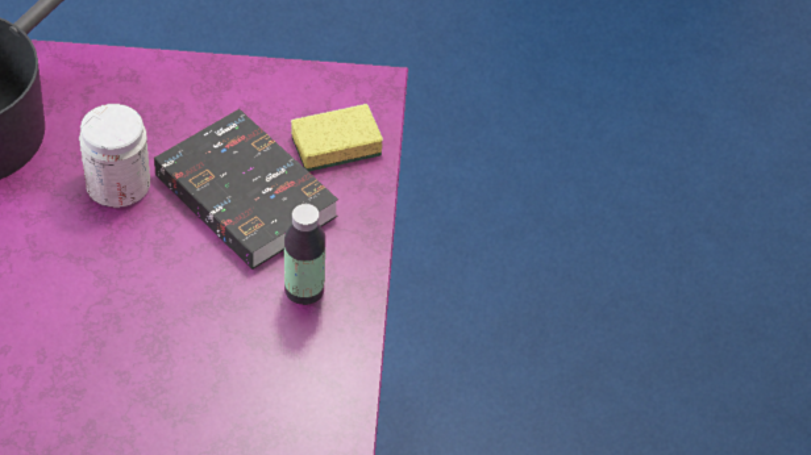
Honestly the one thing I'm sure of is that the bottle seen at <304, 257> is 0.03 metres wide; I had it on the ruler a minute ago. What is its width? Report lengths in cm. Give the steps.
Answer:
Real span = 3.0 cm (your figure)
Answer: 3.0 cm
